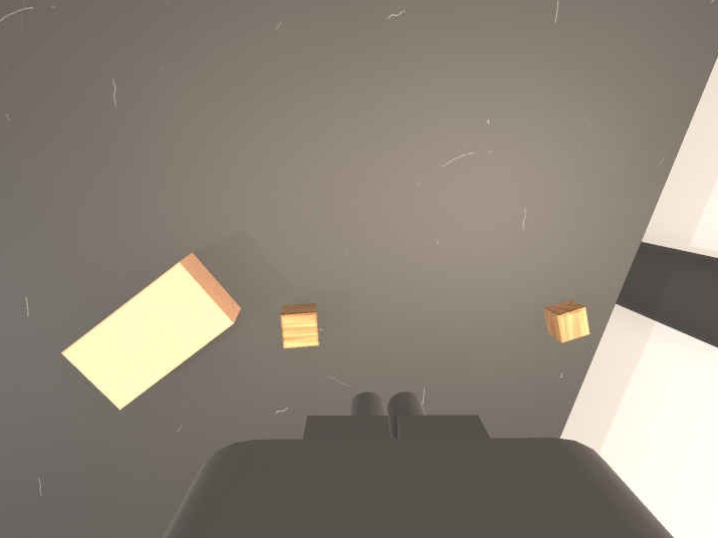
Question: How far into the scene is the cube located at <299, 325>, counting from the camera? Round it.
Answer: Its depth is about 26 centimeters.

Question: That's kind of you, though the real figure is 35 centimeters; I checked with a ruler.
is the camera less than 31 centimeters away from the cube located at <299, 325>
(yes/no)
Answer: No

